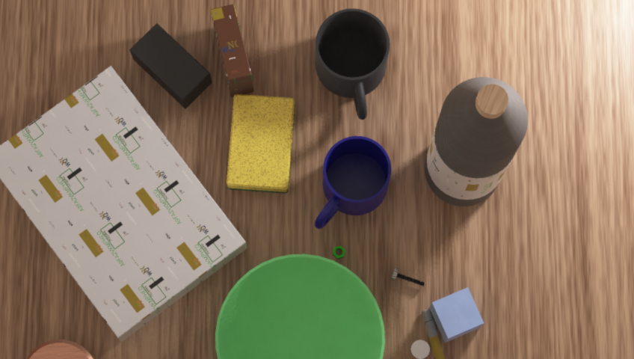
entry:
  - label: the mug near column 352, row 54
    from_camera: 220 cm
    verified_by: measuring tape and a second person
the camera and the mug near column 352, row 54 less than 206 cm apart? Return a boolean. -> false
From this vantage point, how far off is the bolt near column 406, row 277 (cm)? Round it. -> about 213 cm
